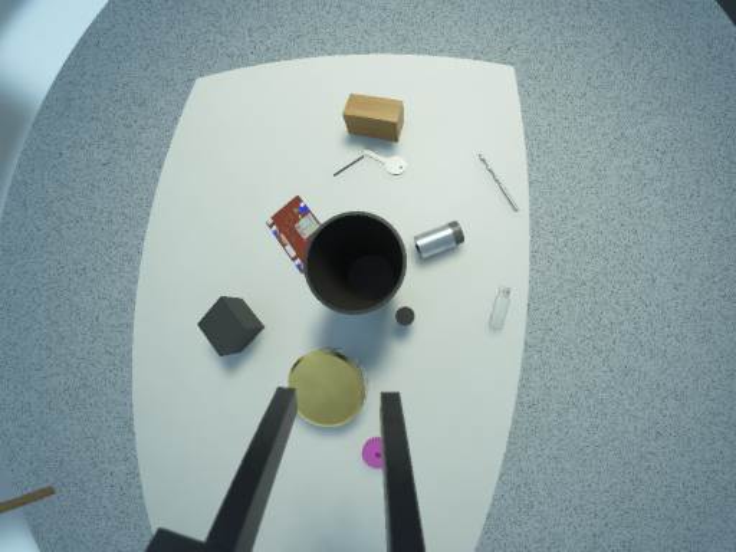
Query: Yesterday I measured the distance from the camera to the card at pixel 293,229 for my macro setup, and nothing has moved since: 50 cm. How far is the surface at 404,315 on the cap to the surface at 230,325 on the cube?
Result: 25.6 cm
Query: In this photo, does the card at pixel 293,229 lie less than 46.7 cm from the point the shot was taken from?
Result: no
